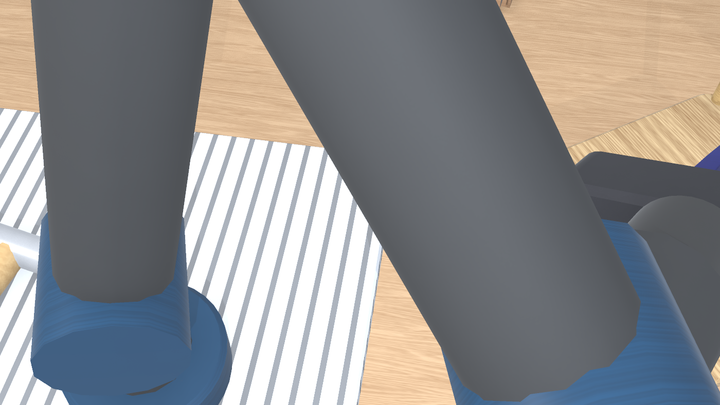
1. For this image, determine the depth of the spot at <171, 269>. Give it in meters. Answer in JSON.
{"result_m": 0.414}
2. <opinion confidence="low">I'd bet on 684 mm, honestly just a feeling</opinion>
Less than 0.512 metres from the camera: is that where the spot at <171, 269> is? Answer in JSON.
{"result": true}
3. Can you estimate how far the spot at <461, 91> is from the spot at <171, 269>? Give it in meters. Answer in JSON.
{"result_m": 0.259}
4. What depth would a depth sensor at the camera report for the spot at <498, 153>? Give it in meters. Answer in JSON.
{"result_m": 0.205}
